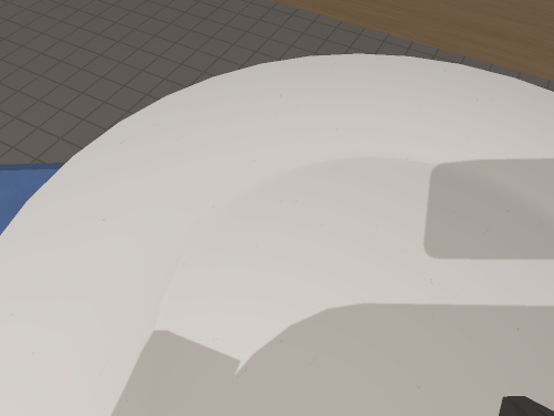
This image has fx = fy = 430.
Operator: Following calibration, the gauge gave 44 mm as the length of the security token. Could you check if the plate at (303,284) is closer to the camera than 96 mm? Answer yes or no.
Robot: No
